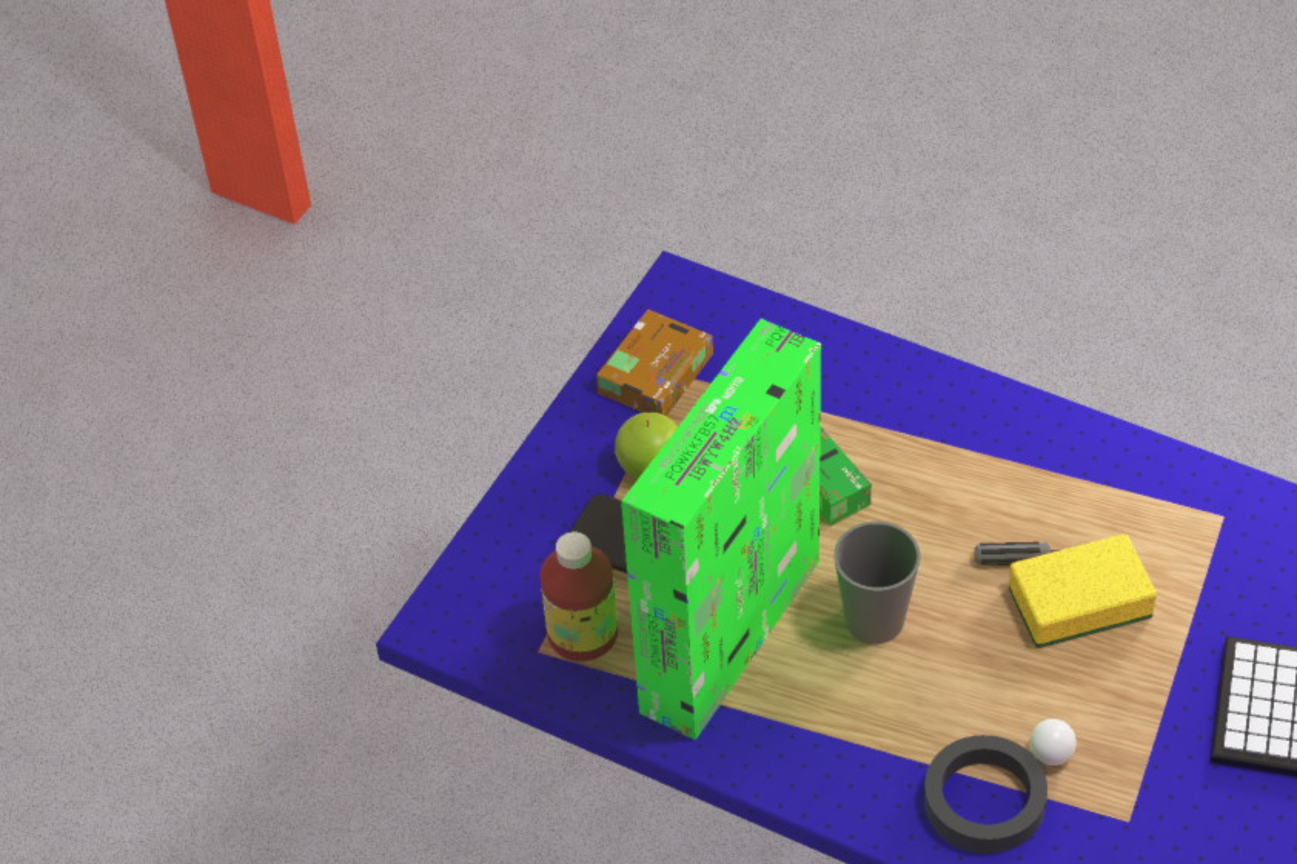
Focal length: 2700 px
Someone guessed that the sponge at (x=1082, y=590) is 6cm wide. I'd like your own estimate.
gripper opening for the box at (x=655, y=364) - 8cm
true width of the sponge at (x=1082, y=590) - 8cm
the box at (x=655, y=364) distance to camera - 260cm
